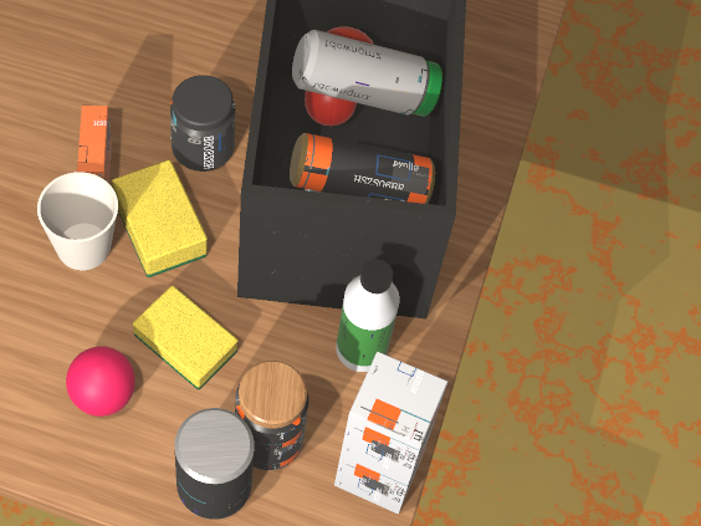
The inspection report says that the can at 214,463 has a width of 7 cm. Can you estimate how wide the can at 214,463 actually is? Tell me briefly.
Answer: That's given as 7 cm.
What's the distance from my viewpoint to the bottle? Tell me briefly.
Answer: The camera is 142 cm from the bottle.
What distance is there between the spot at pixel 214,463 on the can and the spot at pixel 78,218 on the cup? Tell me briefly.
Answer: I get 35 cm.
